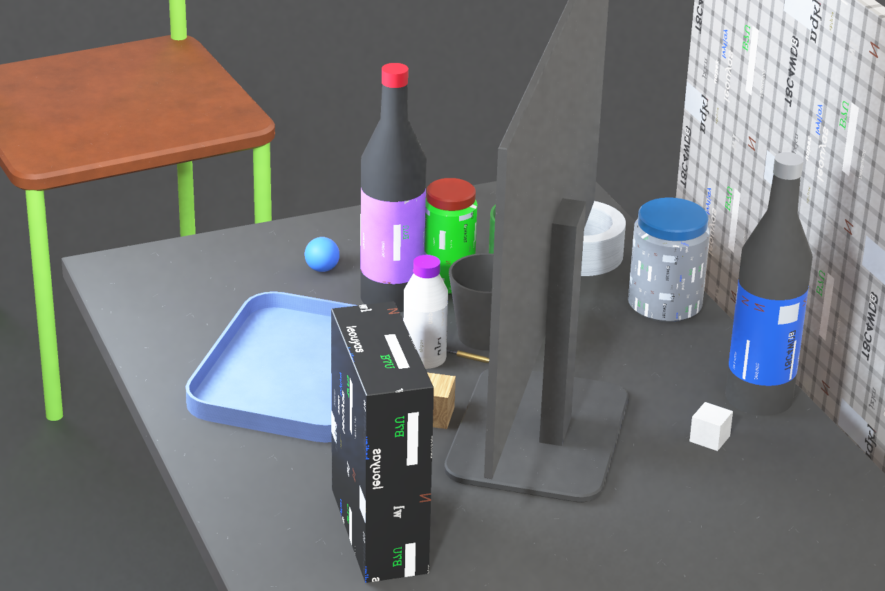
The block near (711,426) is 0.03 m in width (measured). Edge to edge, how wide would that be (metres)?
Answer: 0.03 m wide.
